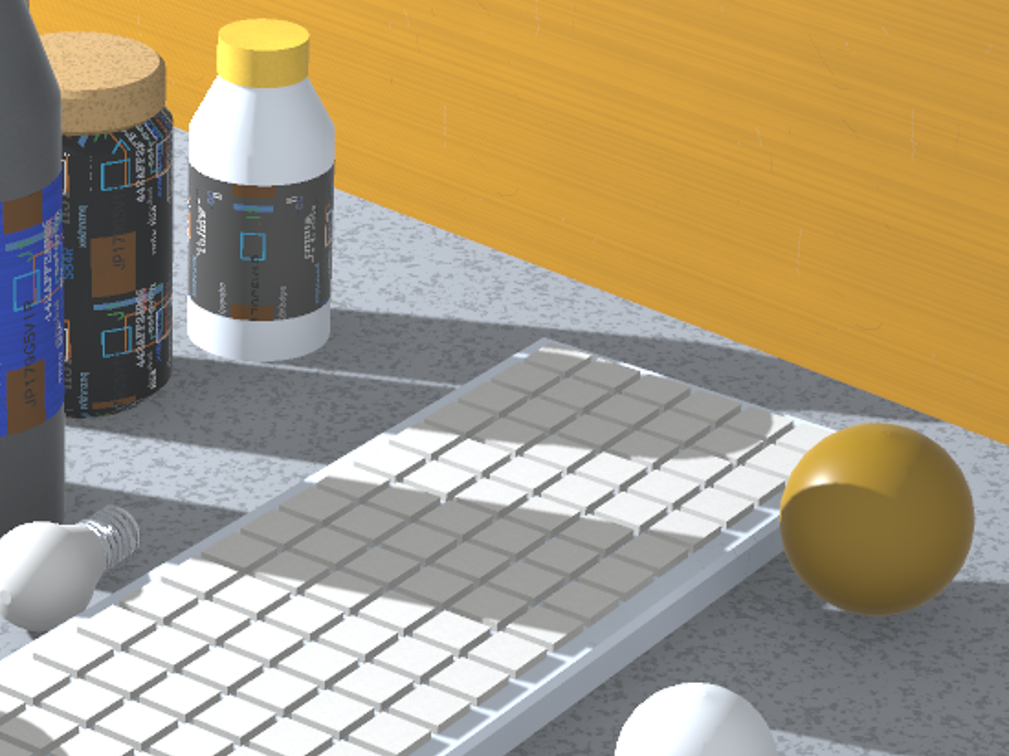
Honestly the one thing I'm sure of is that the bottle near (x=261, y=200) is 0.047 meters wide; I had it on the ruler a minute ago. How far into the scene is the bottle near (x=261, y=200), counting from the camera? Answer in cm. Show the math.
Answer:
True size ~ 4.7 cm (given)
Endpoints: (190, 188), (333, 191)
Size in the image = sqrt((333 - 190)**2 + (191 - 188)**2) = 143 px
Focal length ~ 3640 px
Depth = focal length * true size / size in the image = 3640 * 4.7 / 143 = 119.6 cm
